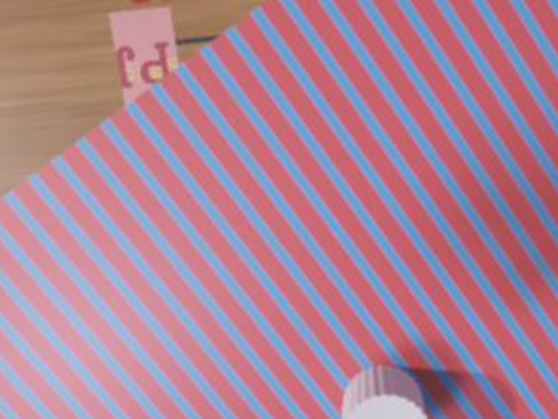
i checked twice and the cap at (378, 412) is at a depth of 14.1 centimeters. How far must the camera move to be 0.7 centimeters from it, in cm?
13.4 centimeters
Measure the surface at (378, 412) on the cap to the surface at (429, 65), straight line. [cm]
~9.3 centimeters
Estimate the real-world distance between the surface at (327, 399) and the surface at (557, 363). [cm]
~6.9 centimeters
